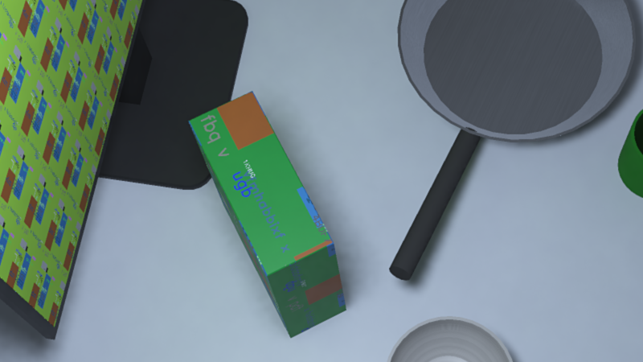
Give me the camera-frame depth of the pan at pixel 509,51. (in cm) 122.5
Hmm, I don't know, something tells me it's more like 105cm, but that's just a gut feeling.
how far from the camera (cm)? 122.5
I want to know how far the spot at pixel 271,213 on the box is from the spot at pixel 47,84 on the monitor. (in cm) 20.5
